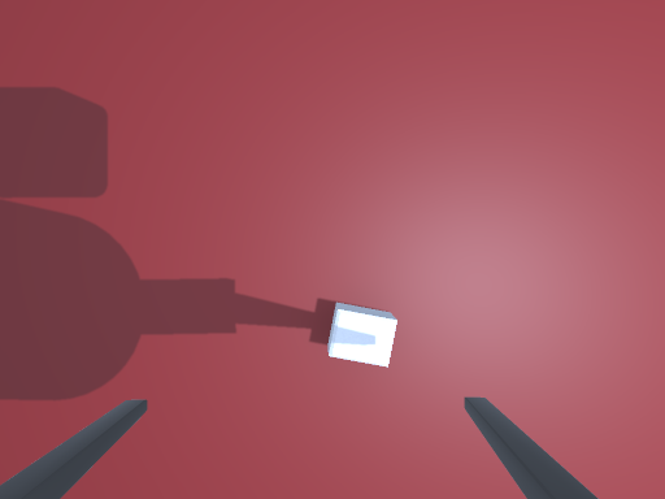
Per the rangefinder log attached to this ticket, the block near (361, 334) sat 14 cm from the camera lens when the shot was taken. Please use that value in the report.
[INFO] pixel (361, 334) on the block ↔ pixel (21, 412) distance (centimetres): 14.1
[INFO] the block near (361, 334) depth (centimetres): 14
